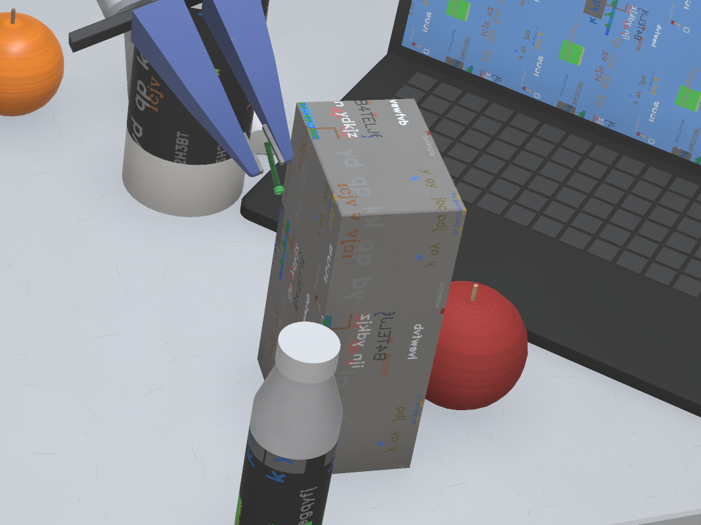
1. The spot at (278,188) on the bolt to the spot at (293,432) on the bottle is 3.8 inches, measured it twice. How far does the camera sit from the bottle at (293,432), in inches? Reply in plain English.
It's 33.4 inches away.
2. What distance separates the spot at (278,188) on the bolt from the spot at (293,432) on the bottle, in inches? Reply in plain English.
3.8 inches, going by the figure you gave.
